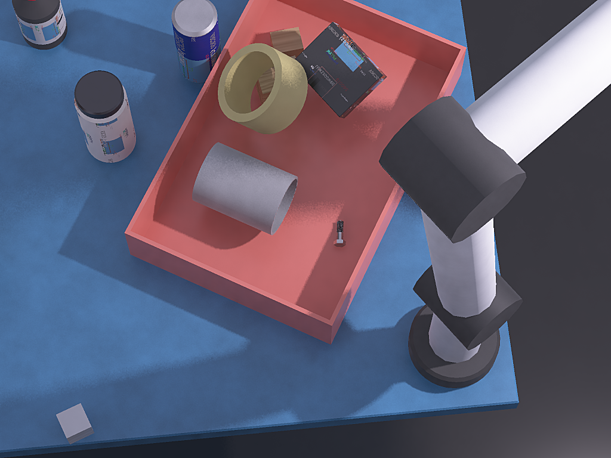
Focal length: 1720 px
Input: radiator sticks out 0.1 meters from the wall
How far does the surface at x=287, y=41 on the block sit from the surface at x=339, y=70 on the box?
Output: roughly 0.11 meters
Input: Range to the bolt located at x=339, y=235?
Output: roughly 2.02 meters
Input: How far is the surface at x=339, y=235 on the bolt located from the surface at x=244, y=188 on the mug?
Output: roughly 0.14 meters
